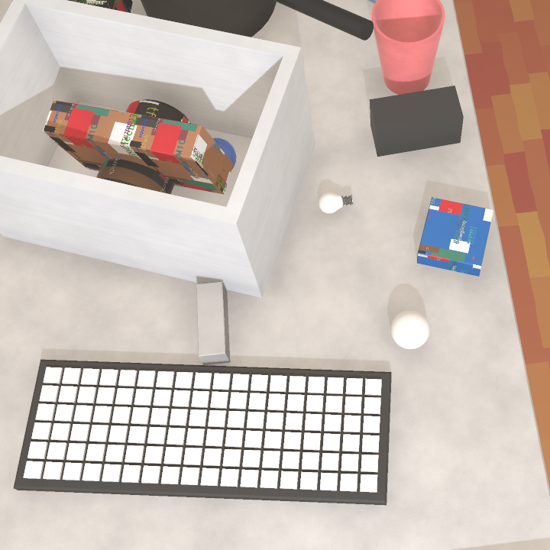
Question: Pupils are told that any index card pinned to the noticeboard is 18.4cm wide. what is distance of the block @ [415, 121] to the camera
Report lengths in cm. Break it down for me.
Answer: Real size ~ 6.3 cm
Endpoints: (412, 93), (421, 148)
Apparent size = sqrt((421 - 412)**2 + (148 - 93)**2) = 56 px
Focal length ~ 880 px
Distance from the camera = focal length * real size / apparent size = 880 * 6.3 / 56 = 99.0 cm
